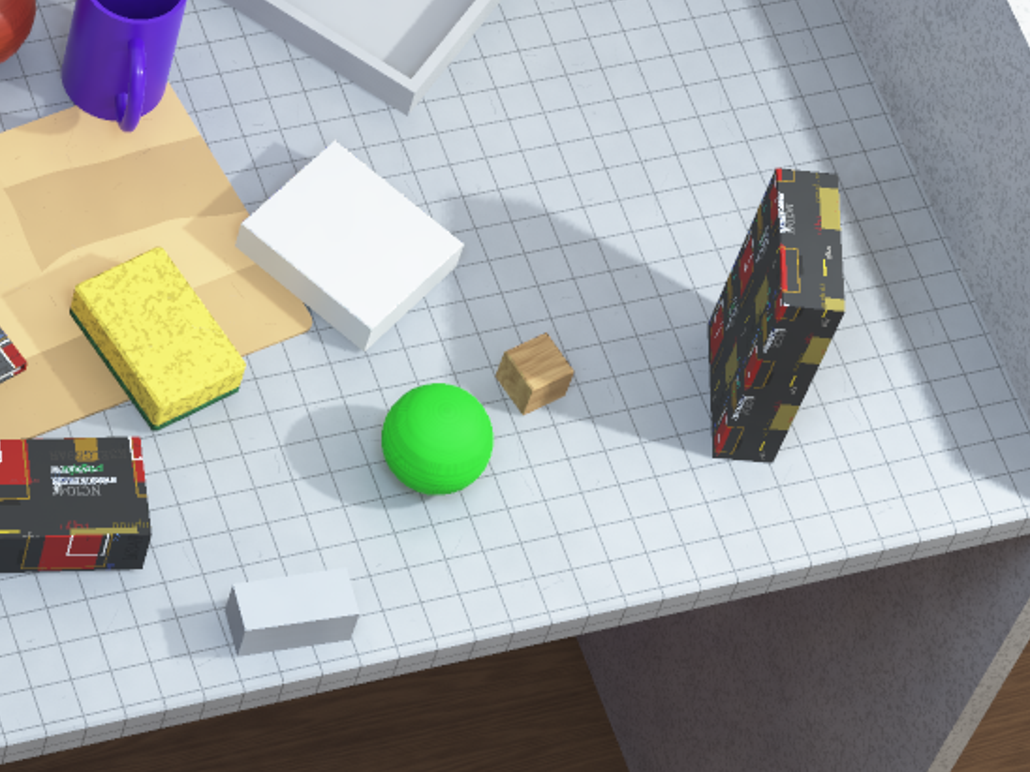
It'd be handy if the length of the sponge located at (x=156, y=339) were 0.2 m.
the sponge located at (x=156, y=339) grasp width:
0.07 m.
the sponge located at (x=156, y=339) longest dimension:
0.1 m.
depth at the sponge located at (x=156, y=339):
3 m.
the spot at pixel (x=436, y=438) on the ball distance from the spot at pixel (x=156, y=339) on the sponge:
0.18 m.
